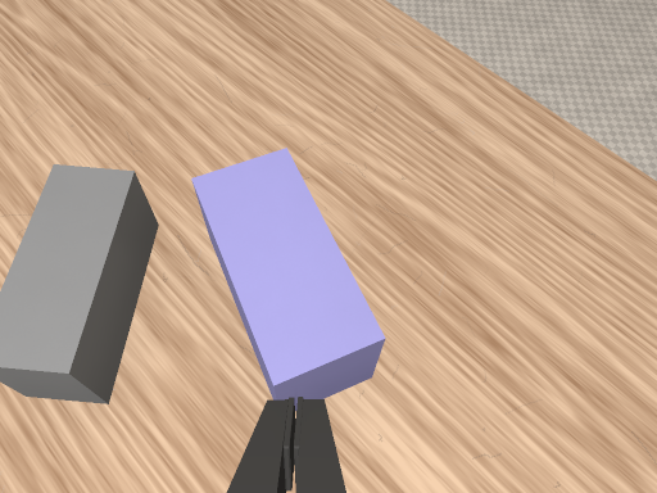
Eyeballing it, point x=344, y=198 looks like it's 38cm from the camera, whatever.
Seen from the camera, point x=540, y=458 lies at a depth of 23.7cm.
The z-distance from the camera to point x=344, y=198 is 30.2cm.
